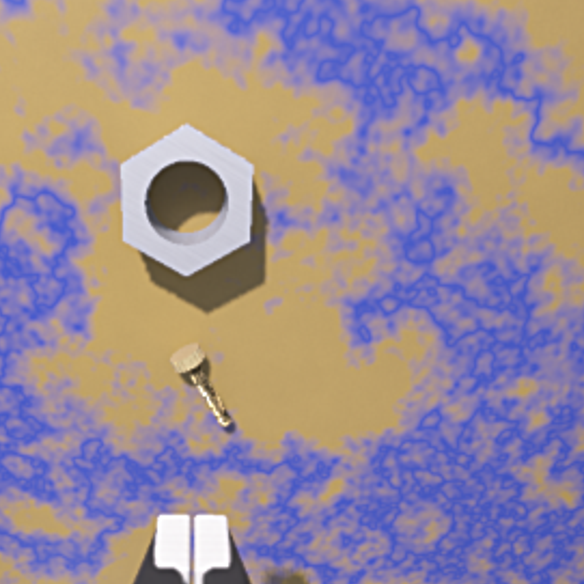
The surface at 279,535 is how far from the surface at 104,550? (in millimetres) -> 73
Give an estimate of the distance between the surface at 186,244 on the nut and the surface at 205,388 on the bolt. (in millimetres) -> 56
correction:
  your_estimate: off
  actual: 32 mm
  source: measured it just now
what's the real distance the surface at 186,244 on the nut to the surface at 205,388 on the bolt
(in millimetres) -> 32
